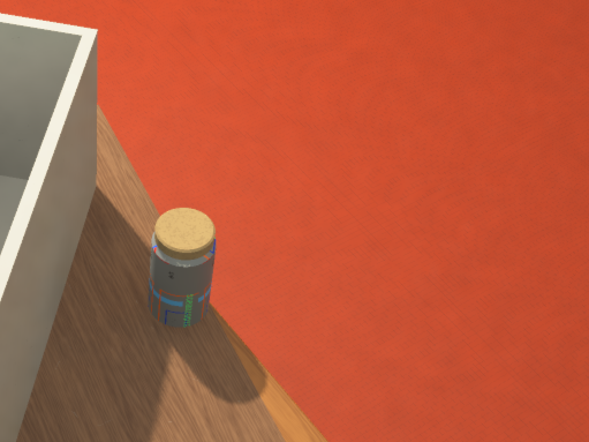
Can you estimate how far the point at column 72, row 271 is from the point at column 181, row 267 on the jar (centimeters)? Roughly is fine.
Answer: 17 centimetres
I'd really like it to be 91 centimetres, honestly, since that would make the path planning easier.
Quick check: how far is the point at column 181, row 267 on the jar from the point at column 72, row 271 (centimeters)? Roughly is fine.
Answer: 17 centimetres
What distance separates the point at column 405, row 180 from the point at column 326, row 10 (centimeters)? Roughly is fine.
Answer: 54 centimetres
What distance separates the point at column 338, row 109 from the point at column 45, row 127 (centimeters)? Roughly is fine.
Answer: 124 centimetres
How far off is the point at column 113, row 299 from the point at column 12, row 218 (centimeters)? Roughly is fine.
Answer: 15 centimetres
